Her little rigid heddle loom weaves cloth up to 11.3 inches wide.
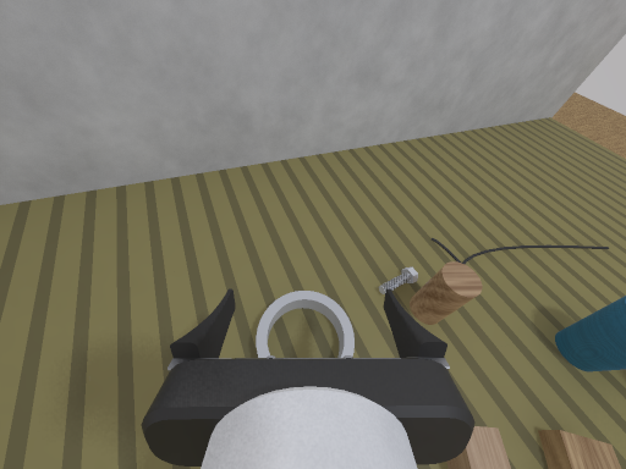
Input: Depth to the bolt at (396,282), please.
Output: about 12.2 inches
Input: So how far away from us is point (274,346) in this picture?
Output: about 10.2 inches
